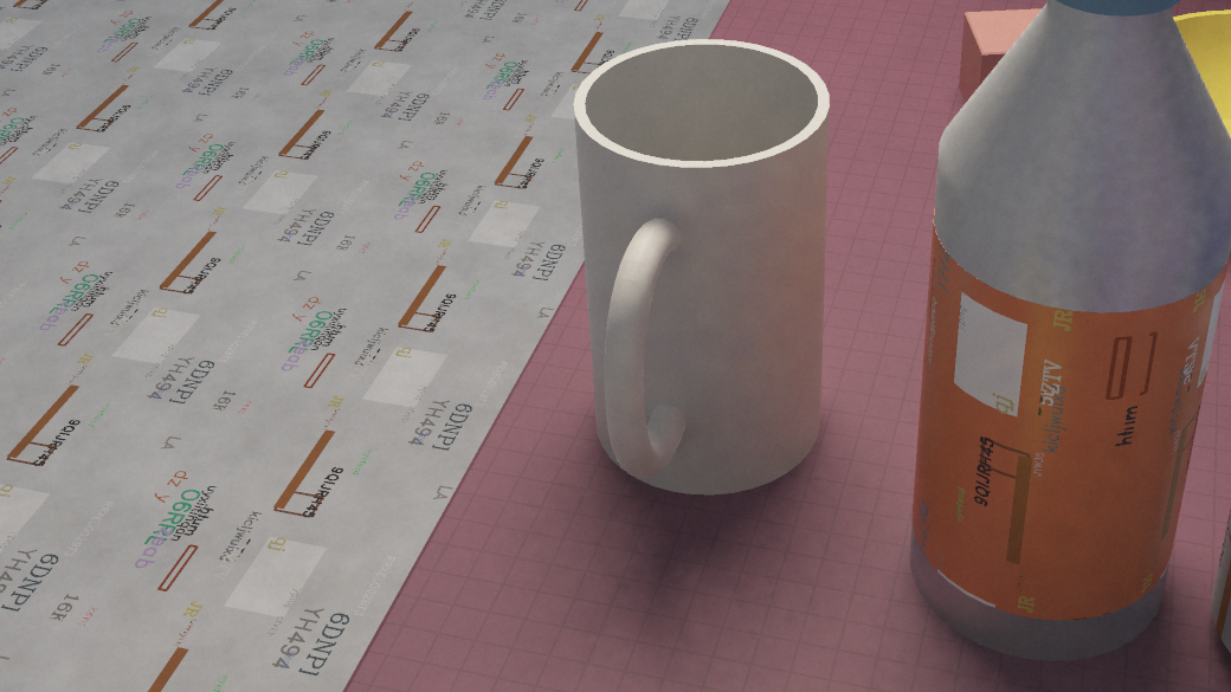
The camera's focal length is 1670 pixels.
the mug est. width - 2.6 in.
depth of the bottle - 14.2 in.
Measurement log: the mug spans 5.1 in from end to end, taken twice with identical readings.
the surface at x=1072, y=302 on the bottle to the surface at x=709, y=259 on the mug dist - 4.1 in.
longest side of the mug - 5.1 in.
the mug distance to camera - 17.1 in.
